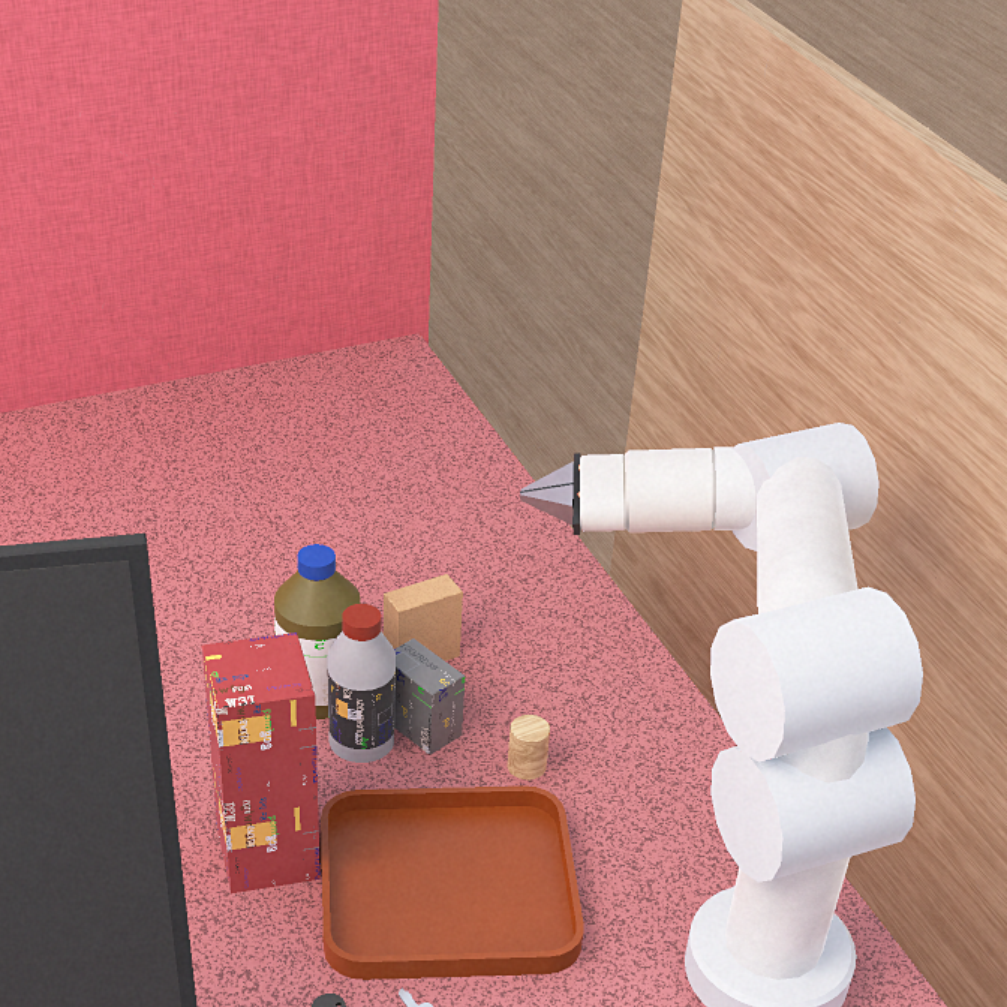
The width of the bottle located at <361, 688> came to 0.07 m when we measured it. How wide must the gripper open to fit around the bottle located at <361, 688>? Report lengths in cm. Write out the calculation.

Physical size ≈ 7.0 cm (given)
So the width is 7.0 cm.
